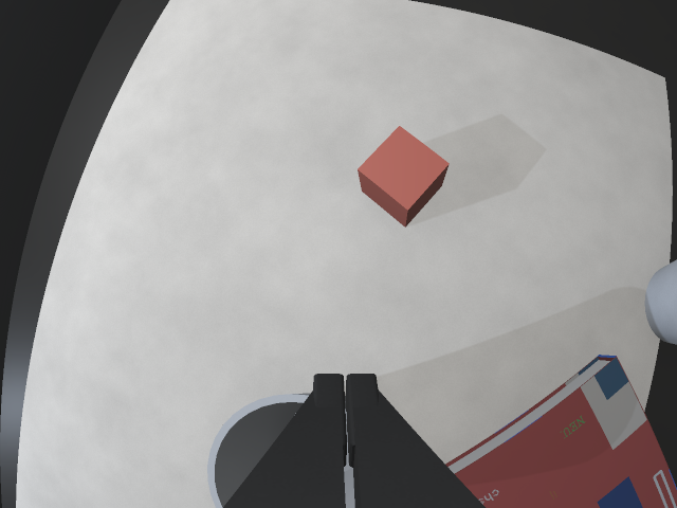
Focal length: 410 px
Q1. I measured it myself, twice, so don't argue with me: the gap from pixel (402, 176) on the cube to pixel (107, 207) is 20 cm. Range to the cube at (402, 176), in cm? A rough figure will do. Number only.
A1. 20

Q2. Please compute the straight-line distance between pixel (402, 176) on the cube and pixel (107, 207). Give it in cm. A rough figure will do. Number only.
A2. 20

